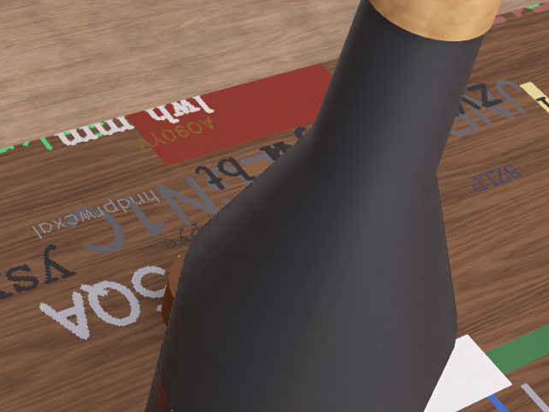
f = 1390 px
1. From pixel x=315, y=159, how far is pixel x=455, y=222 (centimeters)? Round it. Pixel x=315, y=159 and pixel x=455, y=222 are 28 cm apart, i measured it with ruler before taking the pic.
28 cm, as you mentioned.
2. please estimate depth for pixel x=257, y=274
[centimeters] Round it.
It's 26 cm away.
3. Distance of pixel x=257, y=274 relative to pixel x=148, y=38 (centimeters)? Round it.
131 cm
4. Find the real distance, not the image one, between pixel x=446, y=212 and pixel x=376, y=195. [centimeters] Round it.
Straight line: 28 cm.
